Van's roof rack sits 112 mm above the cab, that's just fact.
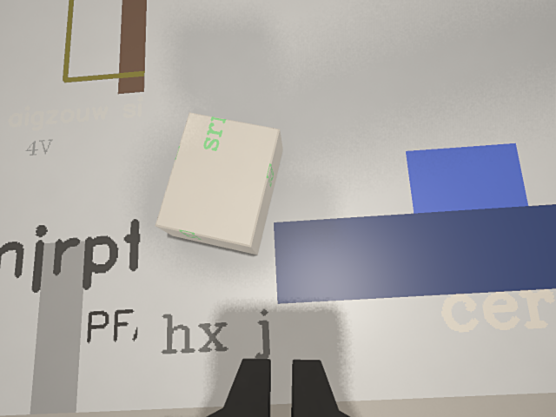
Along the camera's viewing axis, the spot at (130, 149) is 242 mm out.
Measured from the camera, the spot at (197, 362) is 211 mm away.
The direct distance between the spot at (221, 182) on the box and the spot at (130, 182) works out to 66 mm.
